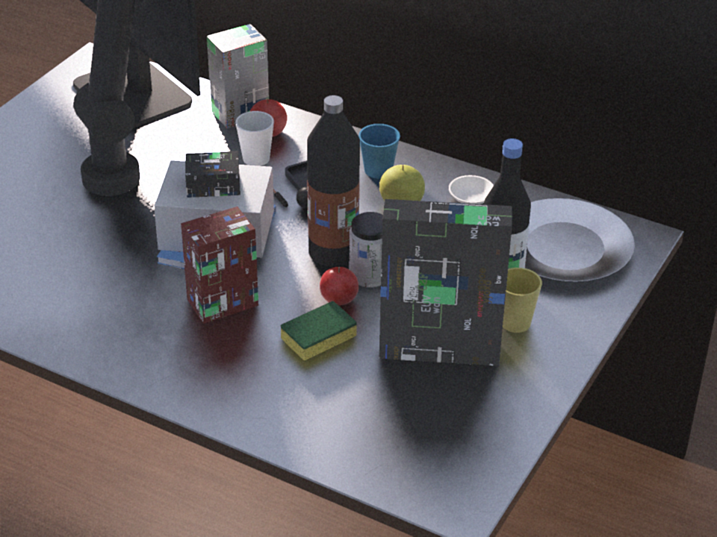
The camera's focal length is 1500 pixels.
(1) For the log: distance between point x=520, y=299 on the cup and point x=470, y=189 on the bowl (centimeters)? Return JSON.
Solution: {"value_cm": 41}
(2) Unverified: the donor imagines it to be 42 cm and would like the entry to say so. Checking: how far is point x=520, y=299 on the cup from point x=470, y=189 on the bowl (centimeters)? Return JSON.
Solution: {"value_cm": 41}
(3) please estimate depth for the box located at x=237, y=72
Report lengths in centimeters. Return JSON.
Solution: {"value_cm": 286}
